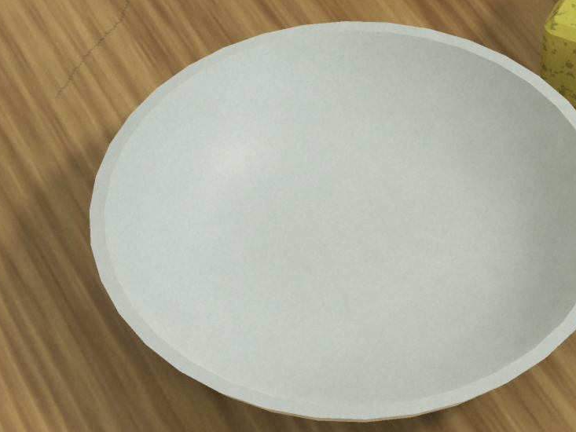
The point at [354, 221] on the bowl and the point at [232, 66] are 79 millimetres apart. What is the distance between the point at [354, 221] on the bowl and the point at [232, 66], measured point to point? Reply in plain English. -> The segment joining the point at [354, 221] on the bowl and the point at [232, 66] has a length of 79 millimetres.
